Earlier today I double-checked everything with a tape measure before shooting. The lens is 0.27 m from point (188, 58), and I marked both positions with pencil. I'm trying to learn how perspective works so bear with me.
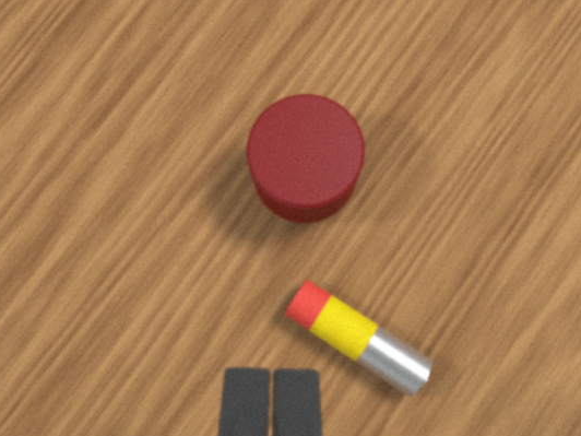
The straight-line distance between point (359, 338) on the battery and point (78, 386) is 0.11 m.
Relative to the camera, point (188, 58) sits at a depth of 0.27 m.
